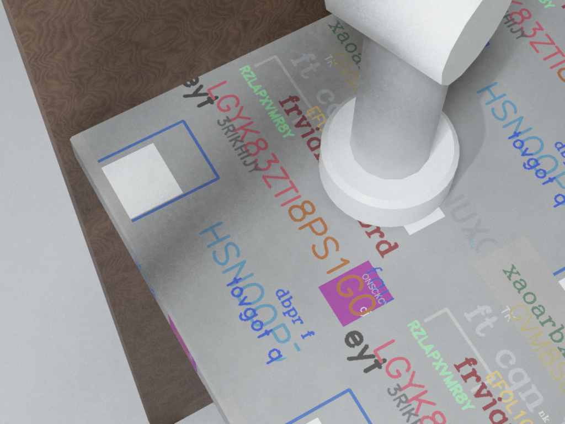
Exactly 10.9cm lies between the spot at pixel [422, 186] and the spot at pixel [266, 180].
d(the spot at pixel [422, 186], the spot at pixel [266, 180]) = 10.9cm
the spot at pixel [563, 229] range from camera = 75.6cm
